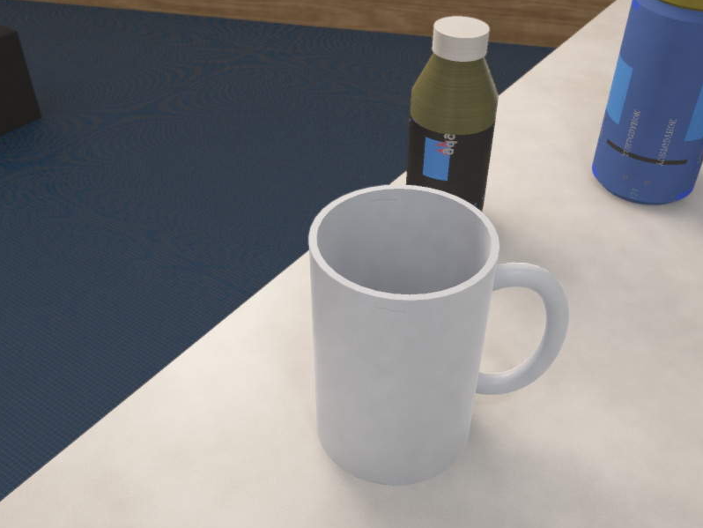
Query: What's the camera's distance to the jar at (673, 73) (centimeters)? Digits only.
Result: 44.5
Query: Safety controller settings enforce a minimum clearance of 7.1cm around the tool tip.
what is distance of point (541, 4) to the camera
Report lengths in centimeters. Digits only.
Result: 282.9
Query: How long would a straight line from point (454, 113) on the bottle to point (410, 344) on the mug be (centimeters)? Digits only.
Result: 18.1
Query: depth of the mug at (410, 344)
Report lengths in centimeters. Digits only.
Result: 27.9
